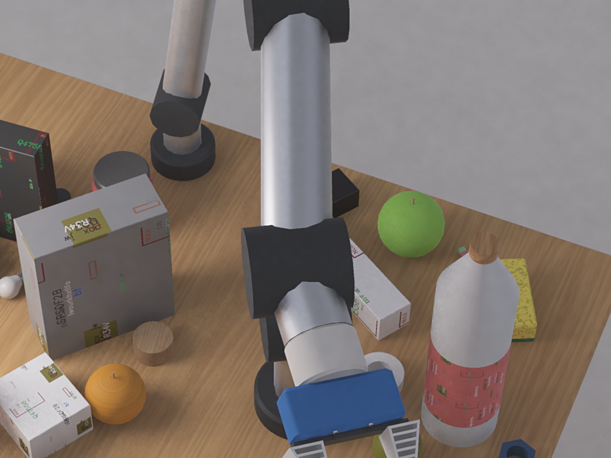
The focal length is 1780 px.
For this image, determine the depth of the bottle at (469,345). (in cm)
188 centimetres
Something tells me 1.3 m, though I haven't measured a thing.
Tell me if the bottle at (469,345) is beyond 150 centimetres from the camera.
yes
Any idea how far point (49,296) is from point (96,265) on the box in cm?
6 centimetres
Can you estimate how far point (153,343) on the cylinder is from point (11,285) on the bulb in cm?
20 centimetres
